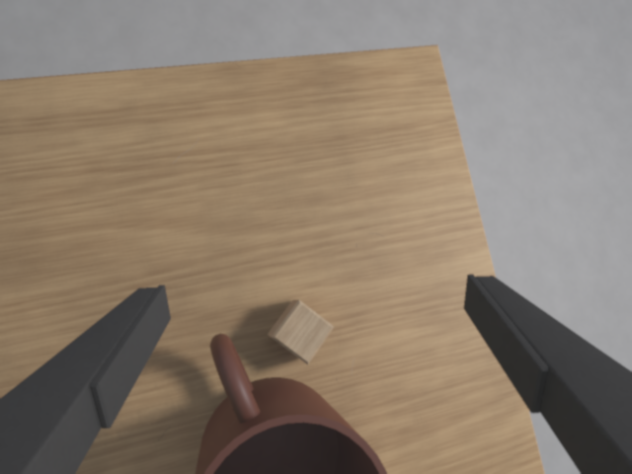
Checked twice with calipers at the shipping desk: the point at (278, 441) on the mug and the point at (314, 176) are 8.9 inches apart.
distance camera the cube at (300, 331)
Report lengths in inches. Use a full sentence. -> Along the camera's viewing axis, the cube at (300, 331) is 12.9 inches out.
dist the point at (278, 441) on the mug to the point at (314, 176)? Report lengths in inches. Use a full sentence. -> Taking depth into account, the point at (278, 441) on the mug and the point at (314, 176) are 8.9 inches apart.
